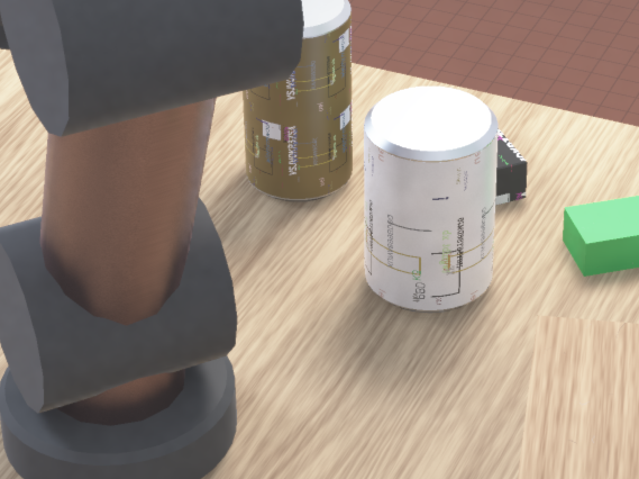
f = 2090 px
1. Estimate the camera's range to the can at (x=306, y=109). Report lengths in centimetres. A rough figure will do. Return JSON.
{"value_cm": 124}
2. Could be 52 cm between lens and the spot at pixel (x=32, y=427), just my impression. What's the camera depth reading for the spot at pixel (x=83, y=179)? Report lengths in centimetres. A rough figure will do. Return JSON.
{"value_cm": 92}
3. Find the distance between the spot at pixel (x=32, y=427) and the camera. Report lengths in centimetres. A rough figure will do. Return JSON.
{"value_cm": 106}
